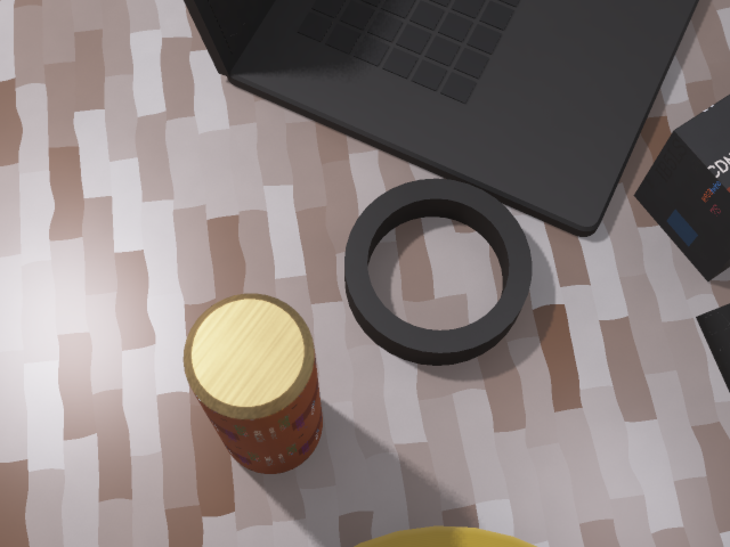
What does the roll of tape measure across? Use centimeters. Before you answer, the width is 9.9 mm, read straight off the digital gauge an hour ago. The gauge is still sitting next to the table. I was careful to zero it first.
About 9.9 centimetres, going by the photo. Is 9.9 mm a typo?
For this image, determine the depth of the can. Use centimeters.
Approximately 39.1 centimetres
